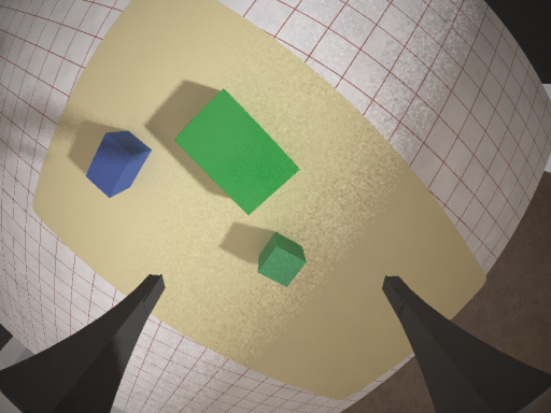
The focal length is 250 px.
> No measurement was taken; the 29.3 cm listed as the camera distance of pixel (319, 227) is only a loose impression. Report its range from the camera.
24.2 cm
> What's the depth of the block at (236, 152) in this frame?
18.7 cm
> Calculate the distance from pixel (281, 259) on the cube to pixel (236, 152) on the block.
9.9 cm
